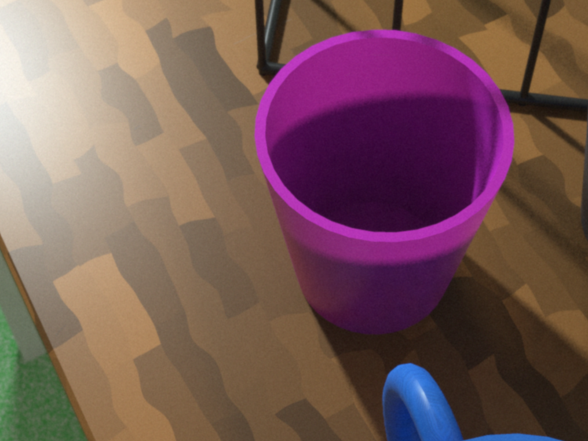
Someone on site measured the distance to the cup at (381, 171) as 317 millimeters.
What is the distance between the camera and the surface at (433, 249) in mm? 264 millimeters
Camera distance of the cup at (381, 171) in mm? 317 millimeters
